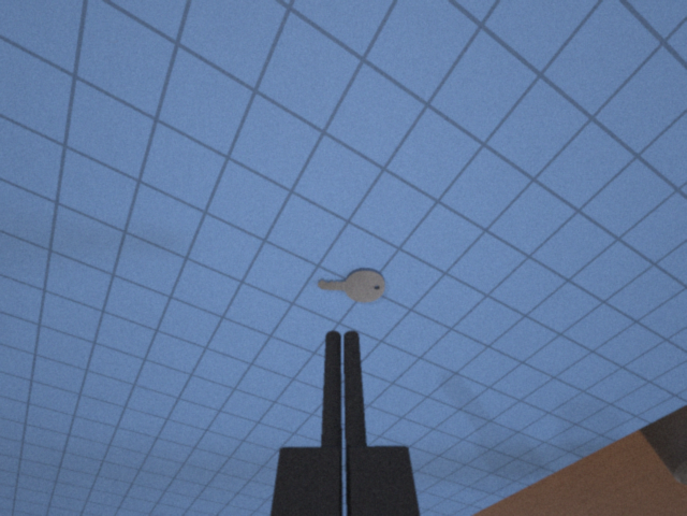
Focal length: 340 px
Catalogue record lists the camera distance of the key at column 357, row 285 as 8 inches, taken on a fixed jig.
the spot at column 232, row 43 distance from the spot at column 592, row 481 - 97 inches
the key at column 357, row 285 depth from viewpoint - 8 inches
